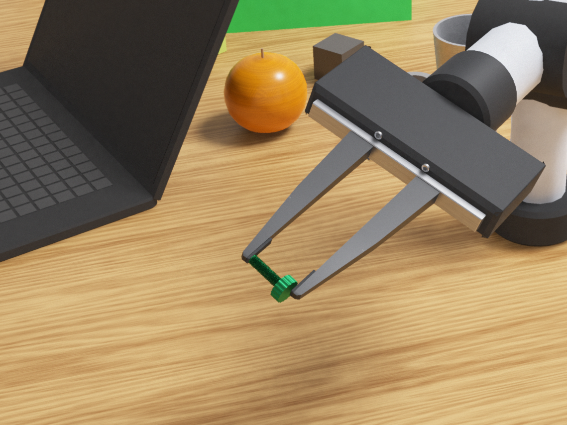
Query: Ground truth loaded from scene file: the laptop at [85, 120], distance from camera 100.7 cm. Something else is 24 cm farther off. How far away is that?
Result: Going by the figure you gave, it's 124.7 cm.
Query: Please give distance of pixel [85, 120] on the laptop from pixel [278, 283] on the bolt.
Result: The 3D distance between pixel [85, 120] on the laptop and pixel [278, 283] on the bolt comes to 54.4 cm.
